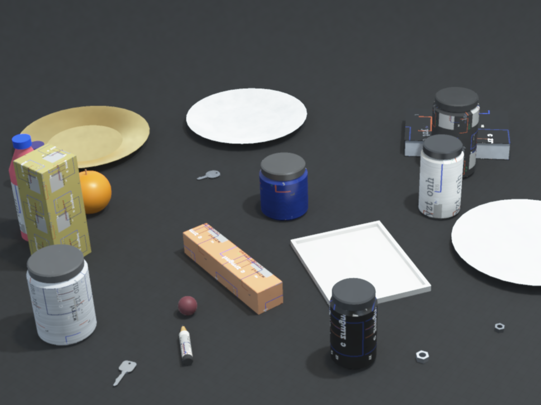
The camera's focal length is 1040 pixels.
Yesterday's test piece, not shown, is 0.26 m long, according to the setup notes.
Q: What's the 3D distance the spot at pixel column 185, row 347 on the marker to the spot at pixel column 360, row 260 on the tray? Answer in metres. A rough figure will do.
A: 0.3 m
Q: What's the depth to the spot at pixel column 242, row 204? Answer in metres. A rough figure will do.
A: 1.8 m
